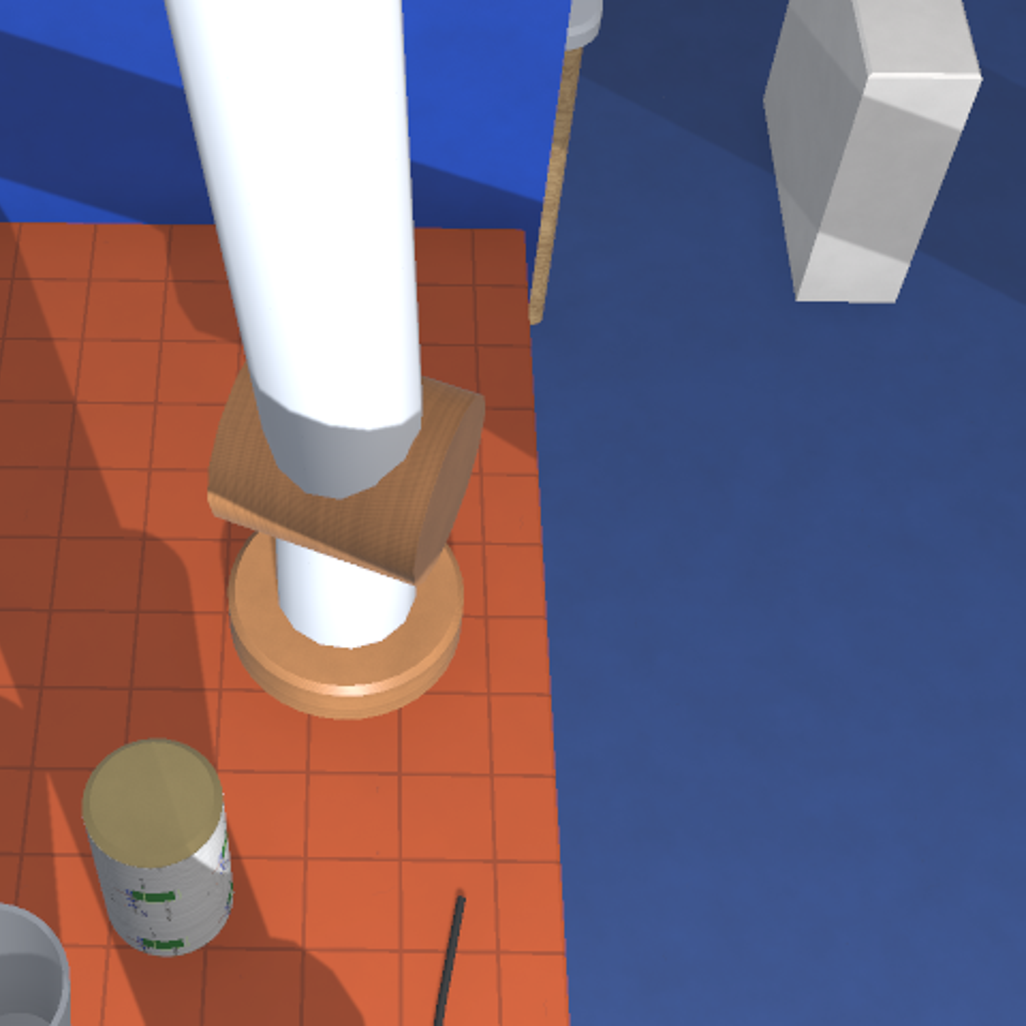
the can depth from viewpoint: 84.6 cm
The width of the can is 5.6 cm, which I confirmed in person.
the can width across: 5.6 cm
